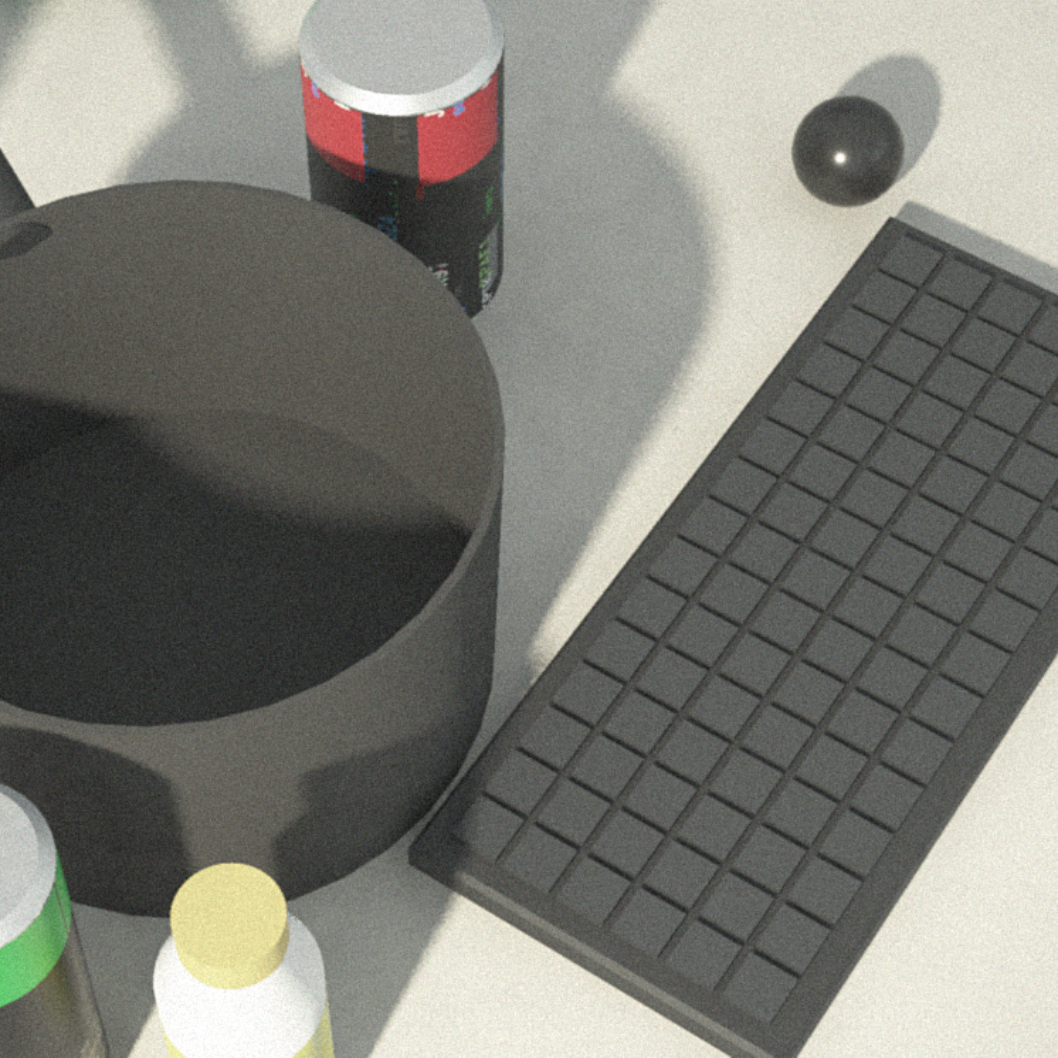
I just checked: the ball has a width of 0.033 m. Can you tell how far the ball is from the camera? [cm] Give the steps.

Real size ~ 3.3 cm (given)
Edges: (792, 151), (904, 151)
Size in pixels = 904 - 792 = 112 px
Focal length ~ 2830 px
Depth = focal length * real size / size in pixels = 2830 * 3.3 / 112 = 83.4 cm
